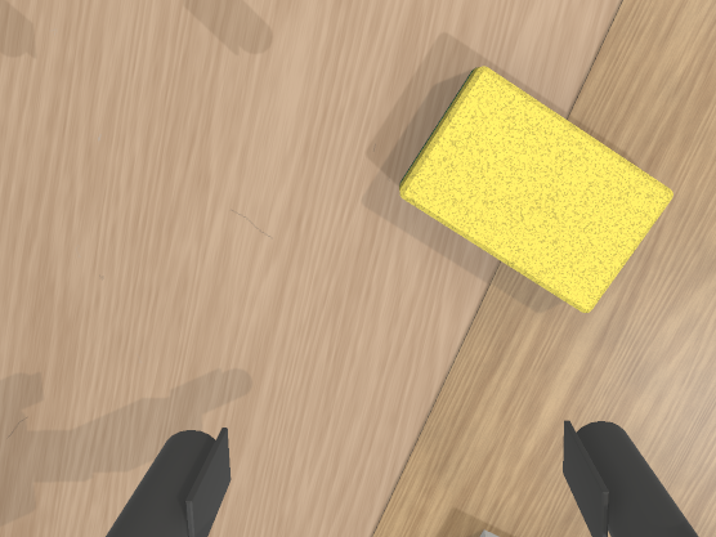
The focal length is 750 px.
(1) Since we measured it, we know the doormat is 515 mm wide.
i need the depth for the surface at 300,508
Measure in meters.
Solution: 0.355 m
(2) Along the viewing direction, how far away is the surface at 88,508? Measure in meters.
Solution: 0.36 m
